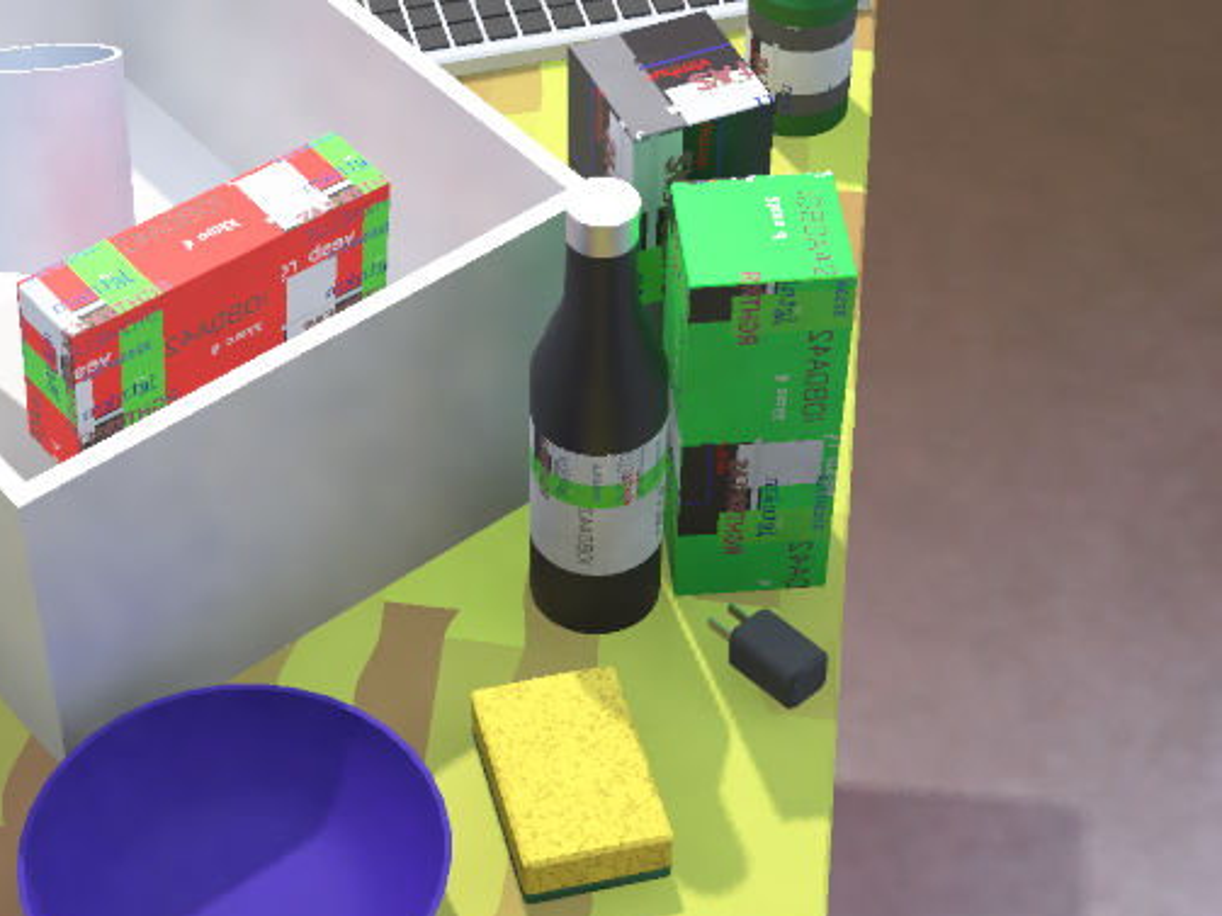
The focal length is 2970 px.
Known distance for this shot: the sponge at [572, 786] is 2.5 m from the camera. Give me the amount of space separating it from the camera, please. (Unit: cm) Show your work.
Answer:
Distance = 250.0 cm, as given
Answer: 250.0 cm
